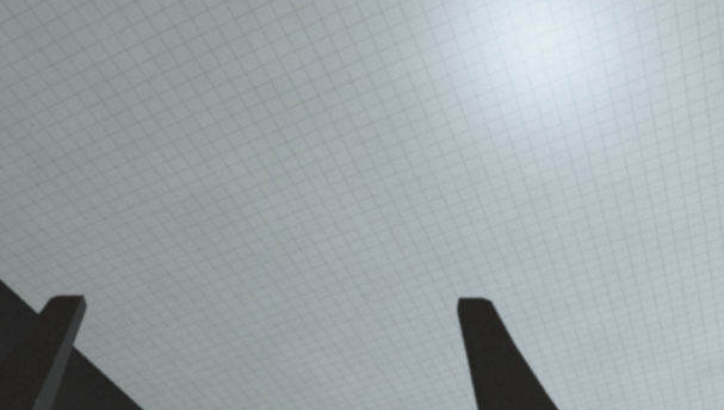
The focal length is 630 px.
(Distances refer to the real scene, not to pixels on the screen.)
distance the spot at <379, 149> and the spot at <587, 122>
15 cm
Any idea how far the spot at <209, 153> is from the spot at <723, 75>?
36 cm
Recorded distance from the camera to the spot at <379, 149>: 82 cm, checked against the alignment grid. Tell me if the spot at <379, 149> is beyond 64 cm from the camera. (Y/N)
Y
